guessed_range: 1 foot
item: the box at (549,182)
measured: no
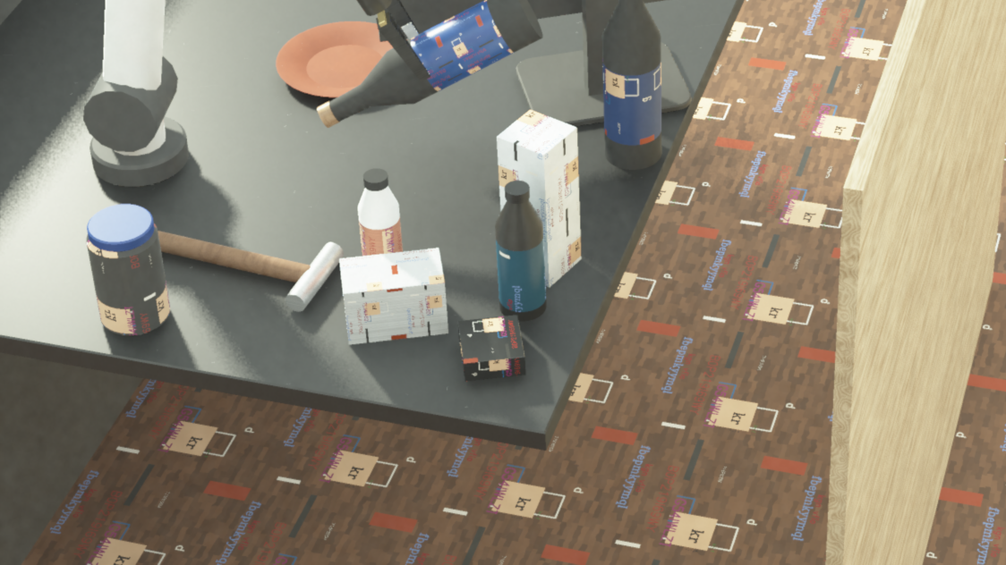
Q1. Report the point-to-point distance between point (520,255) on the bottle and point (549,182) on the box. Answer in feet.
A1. Approximately 0.3 feet

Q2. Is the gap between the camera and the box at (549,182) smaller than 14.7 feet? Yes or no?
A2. Yes

